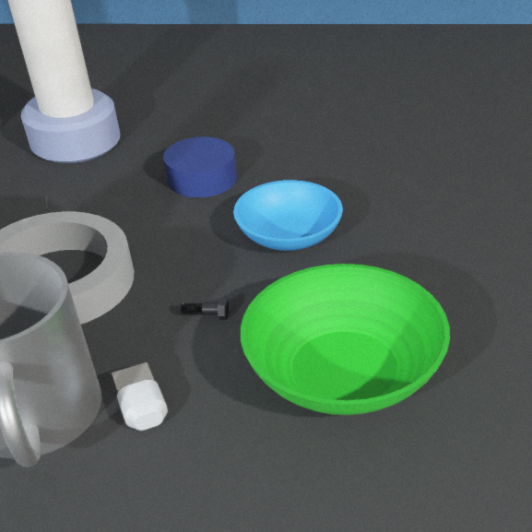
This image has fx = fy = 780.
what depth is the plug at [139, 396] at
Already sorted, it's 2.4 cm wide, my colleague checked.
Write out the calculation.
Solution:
Real span ≈ 2.4 cm (given)
Opposite edges: (119, 404), (159, 390)
Span in the image = √((159 − 119)² + (404 − 390)²) = 42 px
Distance from the camera = focal length × real span / span in the image = 780 × 2.4 / 42 = 44.6 cm
